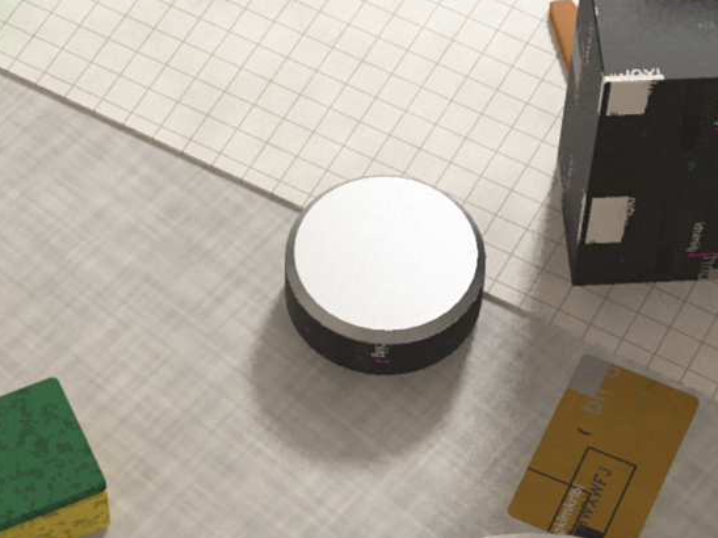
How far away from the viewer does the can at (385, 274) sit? 118.6cm, roughly.
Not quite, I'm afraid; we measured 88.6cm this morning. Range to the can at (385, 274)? 88.6cm.
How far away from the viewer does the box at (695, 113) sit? 84cm from the camera.
